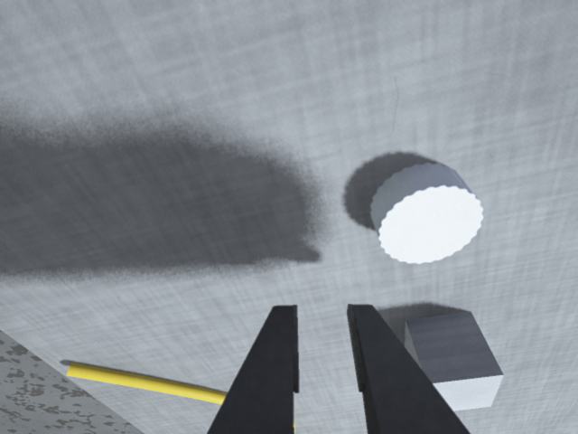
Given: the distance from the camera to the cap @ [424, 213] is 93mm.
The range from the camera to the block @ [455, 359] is 128mm.
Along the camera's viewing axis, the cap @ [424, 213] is 93mm out.
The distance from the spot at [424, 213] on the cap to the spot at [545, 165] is 38mm.
